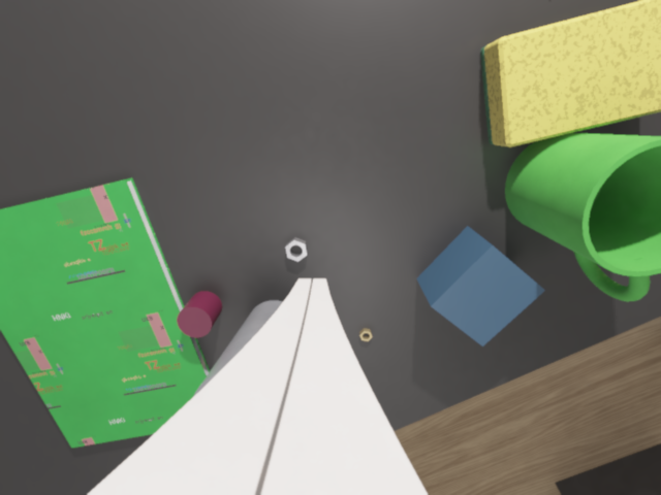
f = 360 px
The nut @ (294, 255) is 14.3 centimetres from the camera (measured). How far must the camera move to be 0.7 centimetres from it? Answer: 13.6 centimetres
